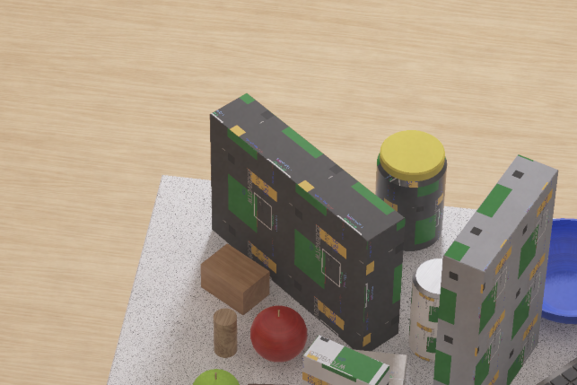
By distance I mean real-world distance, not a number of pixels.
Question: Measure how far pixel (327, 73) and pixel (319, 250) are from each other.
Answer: ~1.5 m

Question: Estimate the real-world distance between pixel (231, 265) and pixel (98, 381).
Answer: ~0.91 m

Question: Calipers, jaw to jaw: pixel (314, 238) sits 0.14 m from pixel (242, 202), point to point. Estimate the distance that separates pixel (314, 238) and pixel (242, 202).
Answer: 0.14 m

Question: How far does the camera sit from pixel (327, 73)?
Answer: ~4.46 m

